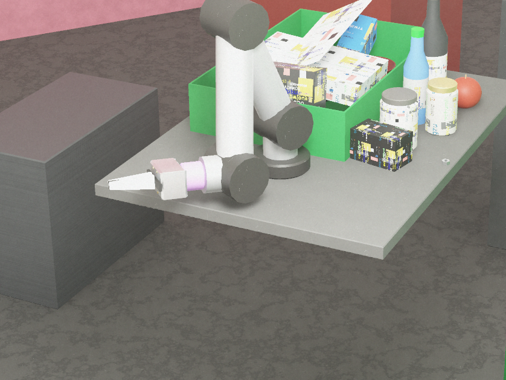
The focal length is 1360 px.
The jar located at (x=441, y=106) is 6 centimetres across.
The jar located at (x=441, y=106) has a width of 6 centimetres.
